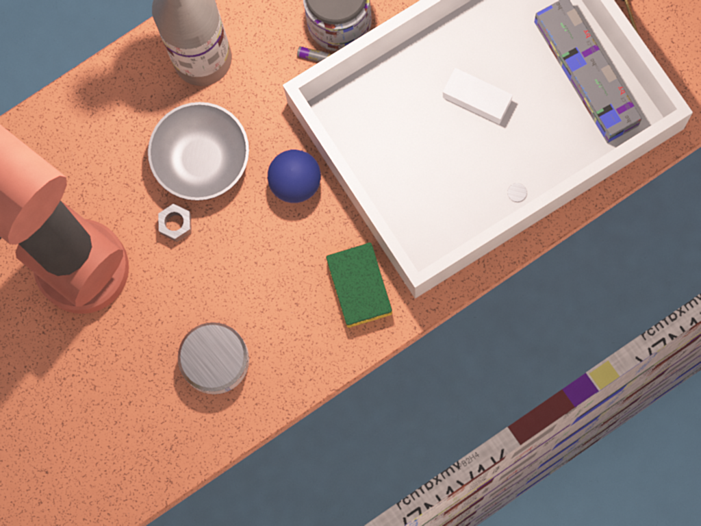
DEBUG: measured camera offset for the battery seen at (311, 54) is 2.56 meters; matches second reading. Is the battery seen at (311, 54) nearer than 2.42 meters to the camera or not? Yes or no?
no
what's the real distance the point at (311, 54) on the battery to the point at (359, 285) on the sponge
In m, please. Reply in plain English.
0.34 meters
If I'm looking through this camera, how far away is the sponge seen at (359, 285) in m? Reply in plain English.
It's 2.48 meters away.
